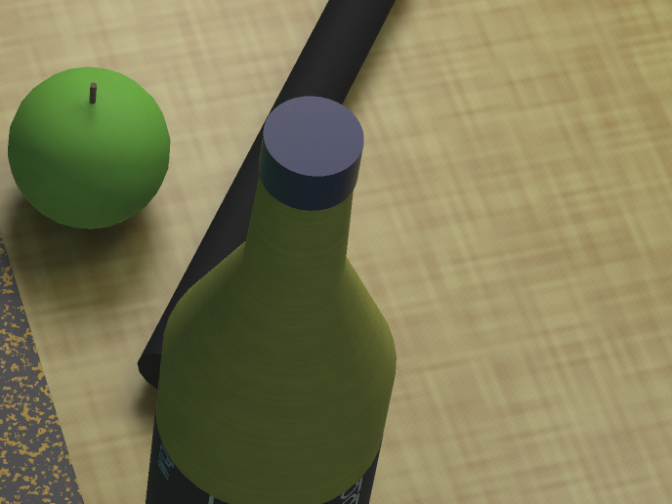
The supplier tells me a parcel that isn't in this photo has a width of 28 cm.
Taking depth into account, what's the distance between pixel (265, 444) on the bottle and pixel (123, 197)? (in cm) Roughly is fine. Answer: 26 cm
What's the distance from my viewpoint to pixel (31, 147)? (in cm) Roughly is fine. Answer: 134 cm
